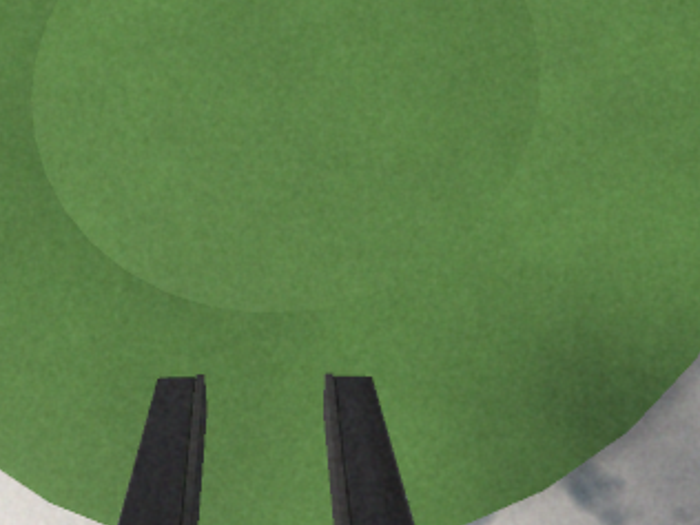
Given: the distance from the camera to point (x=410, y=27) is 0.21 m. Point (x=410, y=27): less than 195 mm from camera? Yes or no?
No

